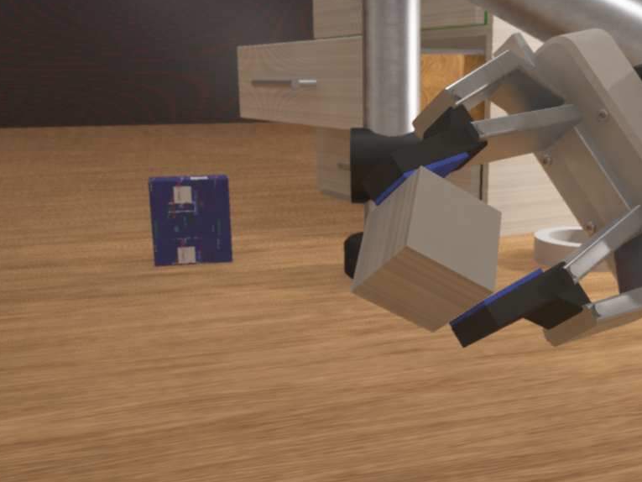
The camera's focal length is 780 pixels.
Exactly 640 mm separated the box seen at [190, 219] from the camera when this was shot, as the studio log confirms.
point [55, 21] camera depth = 2394 mm
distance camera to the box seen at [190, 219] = 640 mm
